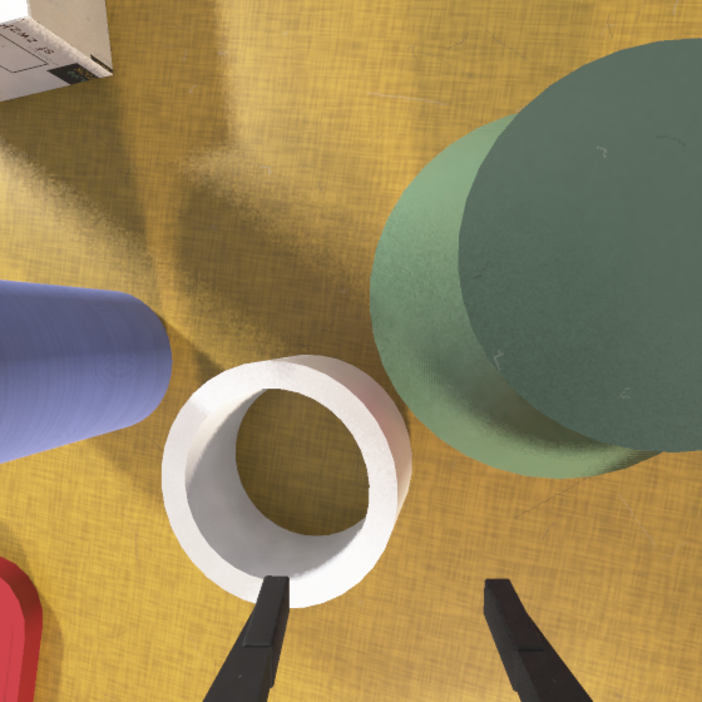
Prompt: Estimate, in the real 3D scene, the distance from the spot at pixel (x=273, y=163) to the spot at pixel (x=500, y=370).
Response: 238 mm

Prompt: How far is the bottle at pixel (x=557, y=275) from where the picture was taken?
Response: 42 mm

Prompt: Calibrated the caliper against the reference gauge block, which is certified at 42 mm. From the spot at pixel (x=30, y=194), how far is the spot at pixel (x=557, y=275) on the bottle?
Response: 316 mm

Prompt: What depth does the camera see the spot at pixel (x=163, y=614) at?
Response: 282 mm

